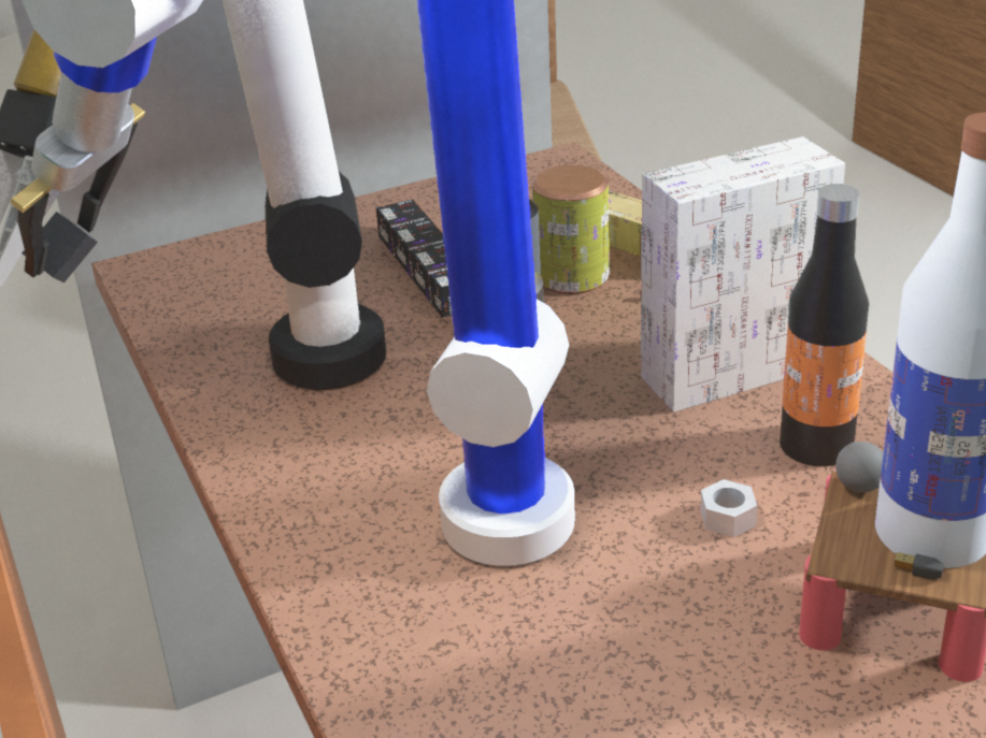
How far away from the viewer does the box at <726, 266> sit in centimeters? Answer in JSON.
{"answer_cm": 111.4}
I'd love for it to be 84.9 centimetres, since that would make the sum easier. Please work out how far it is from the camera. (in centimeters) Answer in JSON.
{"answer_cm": 111.4}
